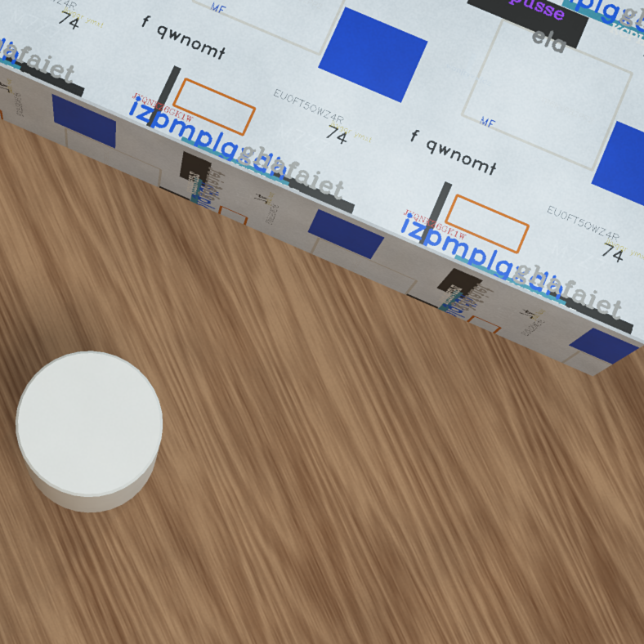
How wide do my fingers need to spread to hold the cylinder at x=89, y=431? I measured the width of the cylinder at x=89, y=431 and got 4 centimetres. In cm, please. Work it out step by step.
Physical size ≈ 4.0 cm (given)
No estimate is needed, so the answer is 4.0 cm.
